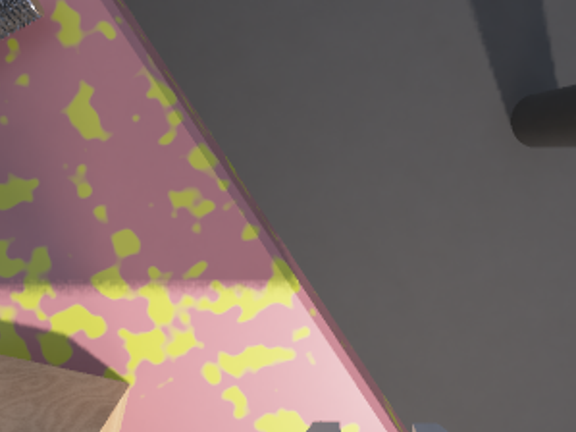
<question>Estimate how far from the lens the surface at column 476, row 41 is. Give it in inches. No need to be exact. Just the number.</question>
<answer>38</answer>
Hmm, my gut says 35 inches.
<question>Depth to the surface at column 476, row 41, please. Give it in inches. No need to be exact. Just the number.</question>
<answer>38</answer>
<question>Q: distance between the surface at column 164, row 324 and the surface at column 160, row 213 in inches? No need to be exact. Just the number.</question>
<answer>1</answer>
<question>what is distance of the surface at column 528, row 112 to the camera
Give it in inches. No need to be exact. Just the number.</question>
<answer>36</answer>
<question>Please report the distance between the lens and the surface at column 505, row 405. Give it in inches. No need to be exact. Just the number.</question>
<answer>41</answer>
